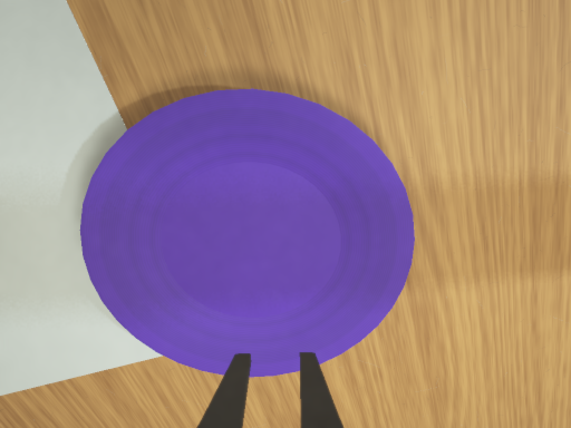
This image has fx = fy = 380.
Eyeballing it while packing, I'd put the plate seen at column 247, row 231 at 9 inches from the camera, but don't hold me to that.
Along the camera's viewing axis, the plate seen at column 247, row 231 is 12 inches out.
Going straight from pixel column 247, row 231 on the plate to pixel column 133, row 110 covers 5 inches.
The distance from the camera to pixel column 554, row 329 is 14 inches.
